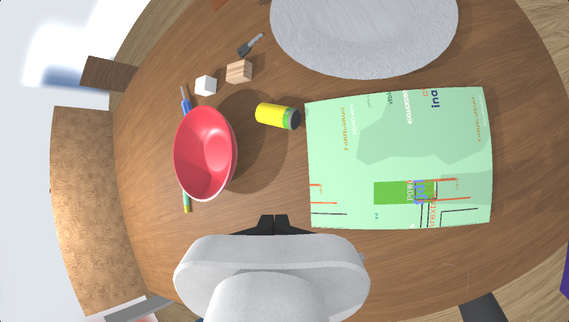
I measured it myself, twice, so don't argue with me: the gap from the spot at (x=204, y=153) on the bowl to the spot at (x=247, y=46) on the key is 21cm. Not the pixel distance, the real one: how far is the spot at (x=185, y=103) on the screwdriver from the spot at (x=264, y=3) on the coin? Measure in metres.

Approximately 0.254 m.

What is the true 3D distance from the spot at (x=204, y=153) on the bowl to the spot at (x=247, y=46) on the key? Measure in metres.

0.21 m.

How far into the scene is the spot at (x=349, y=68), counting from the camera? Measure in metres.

Approximately 0.225 m.

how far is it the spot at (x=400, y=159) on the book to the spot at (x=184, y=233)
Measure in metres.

Approximately 0.449 m.

